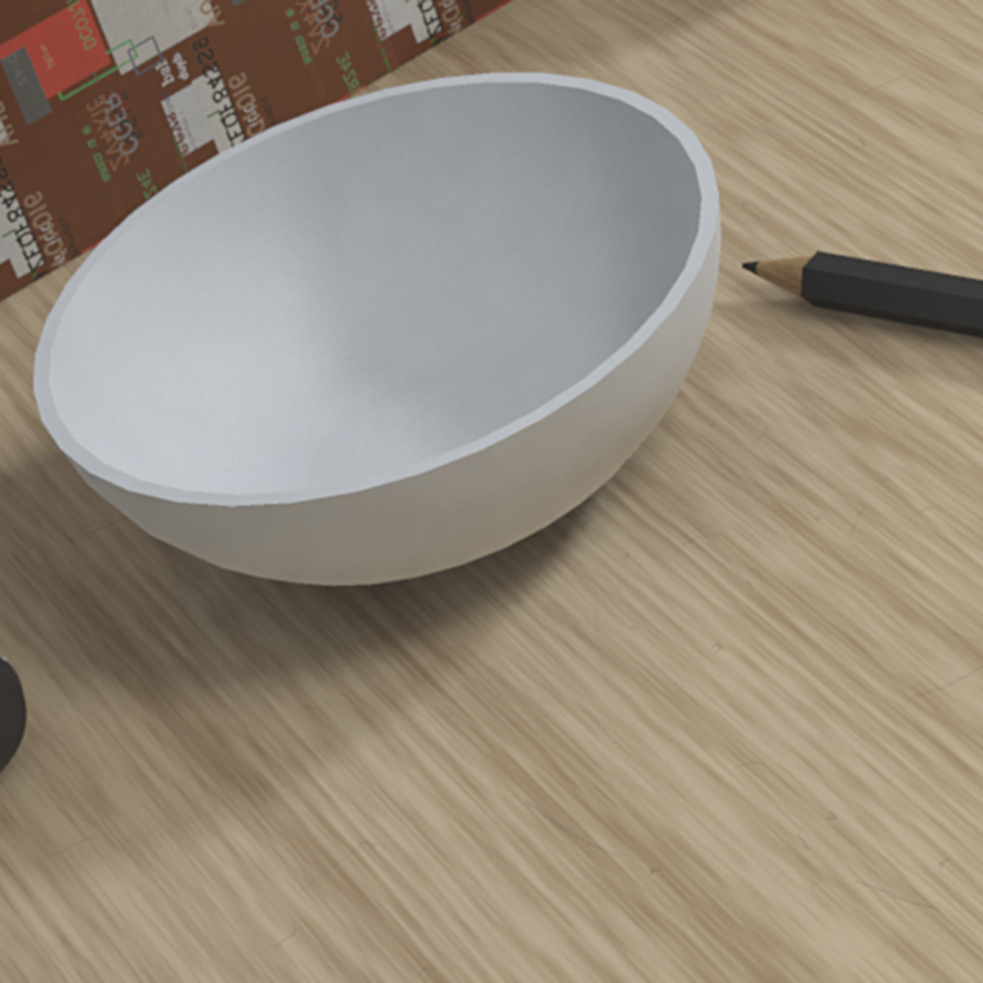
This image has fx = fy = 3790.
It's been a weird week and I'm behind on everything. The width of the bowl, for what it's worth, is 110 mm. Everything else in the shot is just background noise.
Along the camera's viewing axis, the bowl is 664 mm out.
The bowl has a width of 110 mm.
